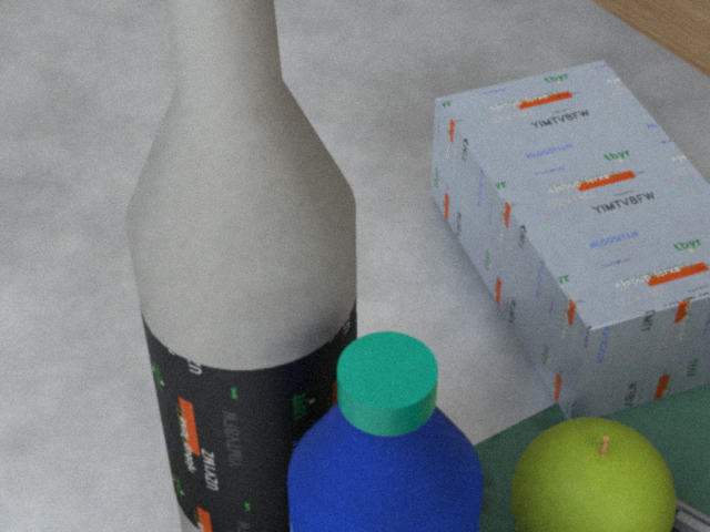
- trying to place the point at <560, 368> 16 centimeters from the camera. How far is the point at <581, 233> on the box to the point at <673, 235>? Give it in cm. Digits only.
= 4.2
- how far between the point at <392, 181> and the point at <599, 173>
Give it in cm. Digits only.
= 13.9
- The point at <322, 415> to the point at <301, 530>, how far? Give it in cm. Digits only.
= 5.3
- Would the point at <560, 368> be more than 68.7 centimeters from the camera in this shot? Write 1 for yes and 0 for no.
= 0
